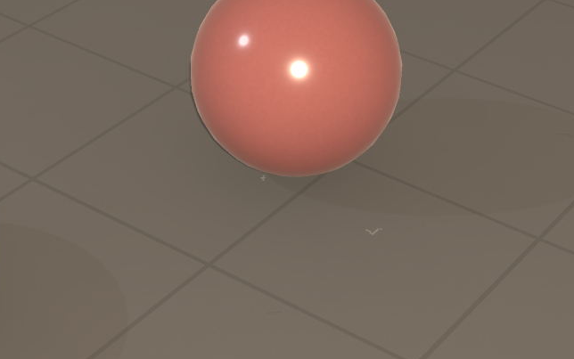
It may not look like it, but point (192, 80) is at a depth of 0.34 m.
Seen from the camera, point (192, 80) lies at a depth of 0.34 m.
